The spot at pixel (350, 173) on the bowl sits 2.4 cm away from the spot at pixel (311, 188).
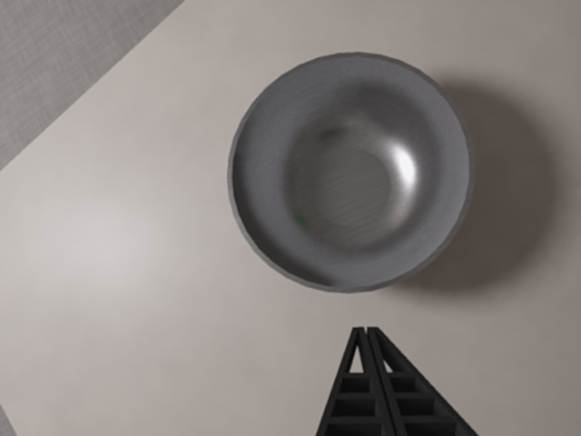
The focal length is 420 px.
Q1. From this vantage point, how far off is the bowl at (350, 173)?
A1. 24 cm.

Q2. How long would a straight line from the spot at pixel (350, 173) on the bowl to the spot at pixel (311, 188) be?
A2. 2.4 cm.

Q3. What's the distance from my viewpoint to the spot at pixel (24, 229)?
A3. 28.5 cm.

